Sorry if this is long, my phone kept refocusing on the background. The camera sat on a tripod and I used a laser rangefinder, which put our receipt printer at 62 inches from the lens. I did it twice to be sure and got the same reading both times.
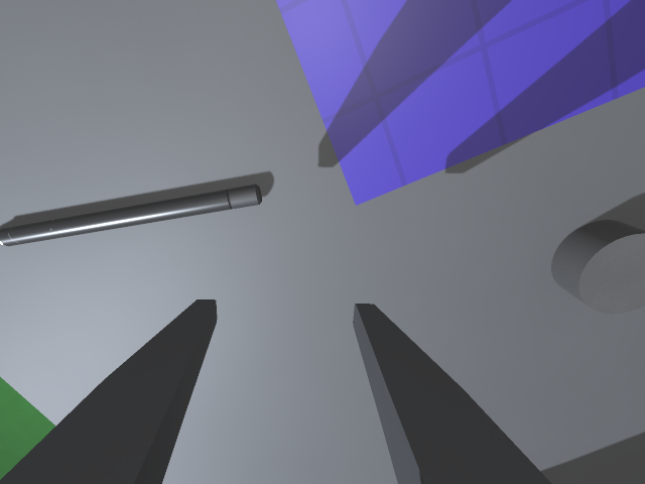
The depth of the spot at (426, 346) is 7 inches.
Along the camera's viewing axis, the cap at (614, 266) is 5.8 inches out.
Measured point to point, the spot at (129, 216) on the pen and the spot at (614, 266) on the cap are 7.7 inches apart.
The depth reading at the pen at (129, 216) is 5.3 inches.
